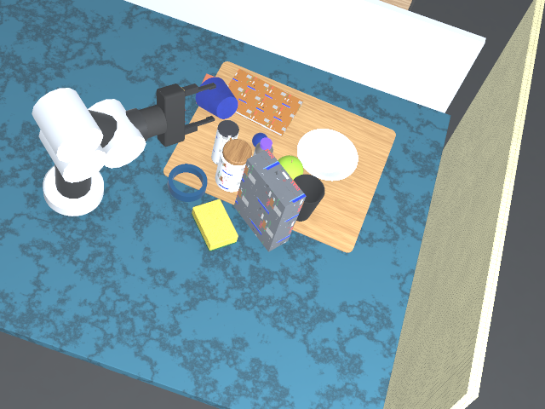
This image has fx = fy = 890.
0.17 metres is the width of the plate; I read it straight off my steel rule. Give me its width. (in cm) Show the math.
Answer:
True size = 17.0 cm (your figure)
Answer: 17.0 cm
